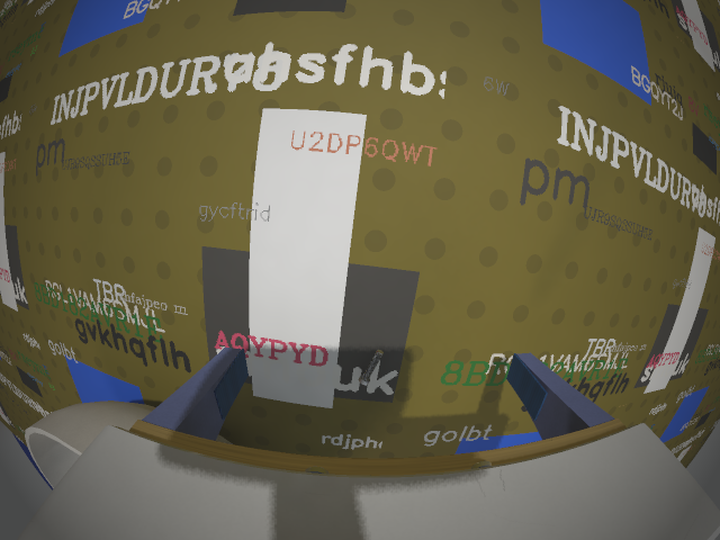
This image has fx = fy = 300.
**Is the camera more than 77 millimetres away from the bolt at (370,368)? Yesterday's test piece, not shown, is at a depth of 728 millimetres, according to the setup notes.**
yes

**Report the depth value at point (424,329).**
approx. 117 millimetres

